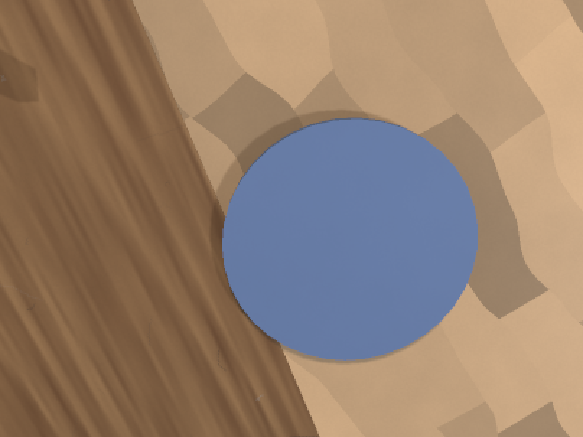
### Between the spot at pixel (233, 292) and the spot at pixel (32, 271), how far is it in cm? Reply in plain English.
7.4 cm or so.

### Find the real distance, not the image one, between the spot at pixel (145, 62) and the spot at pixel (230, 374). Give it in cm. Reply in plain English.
roughly 12.3 cm

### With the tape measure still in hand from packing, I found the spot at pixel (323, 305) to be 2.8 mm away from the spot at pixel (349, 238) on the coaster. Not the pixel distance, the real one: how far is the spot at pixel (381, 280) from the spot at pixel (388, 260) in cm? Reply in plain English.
roughly 0.8 cm

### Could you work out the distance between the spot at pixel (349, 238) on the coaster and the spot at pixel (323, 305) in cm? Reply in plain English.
That 2.8 mm doesn't fit this picture. I'd estimate 2.8 cm.

